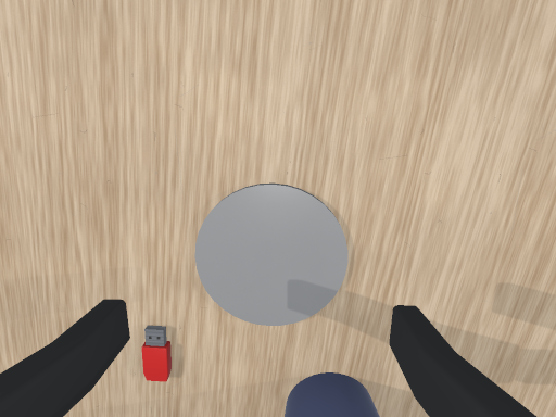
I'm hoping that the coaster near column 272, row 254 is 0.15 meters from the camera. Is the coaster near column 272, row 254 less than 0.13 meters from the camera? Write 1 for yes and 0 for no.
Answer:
0
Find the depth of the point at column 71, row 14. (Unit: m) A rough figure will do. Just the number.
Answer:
0.16
